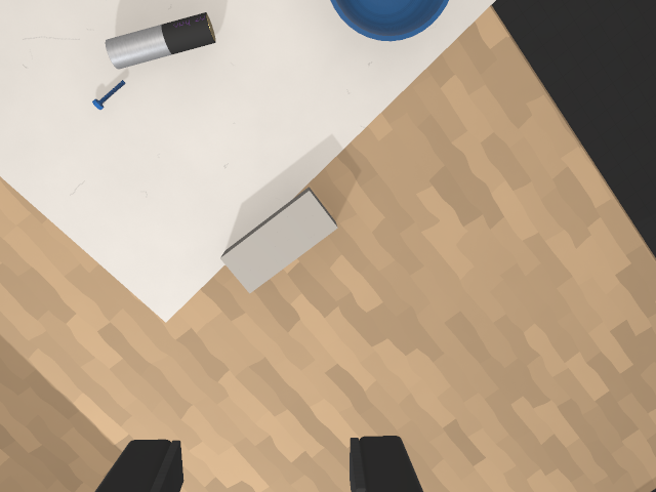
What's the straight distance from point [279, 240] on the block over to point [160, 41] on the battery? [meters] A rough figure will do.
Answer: about 0.14m
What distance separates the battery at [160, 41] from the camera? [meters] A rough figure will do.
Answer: about 0.31m
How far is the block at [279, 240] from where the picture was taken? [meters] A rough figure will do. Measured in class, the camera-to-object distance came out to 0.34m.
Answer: 0.34m
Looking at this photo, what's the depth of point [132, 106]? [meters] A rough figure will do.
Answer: about 0.34m
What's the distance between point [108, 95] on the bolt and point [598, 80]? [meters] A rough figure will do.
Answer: about 1.01m
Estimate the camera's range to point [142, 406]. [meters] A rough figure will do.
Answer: about 0.39m
